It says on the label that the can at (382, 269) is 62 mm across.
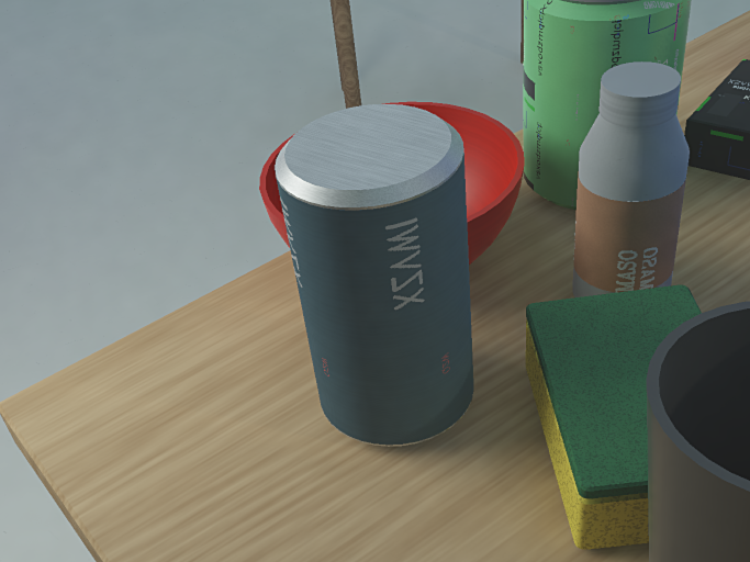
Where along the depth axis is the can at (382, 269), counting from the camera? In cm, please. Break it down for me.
Real size = 6.2 cm (as stated)
Edge pixels: (296, 279), (468, 271)
Size in pixels = √((468 − 296)² + (279 − 271)²) = 172 px
Focal length ≈ 950 px
Distance from the camera = focal length × real size / size in pixels = 950 × 6.2 / 172 = 34.2 cm
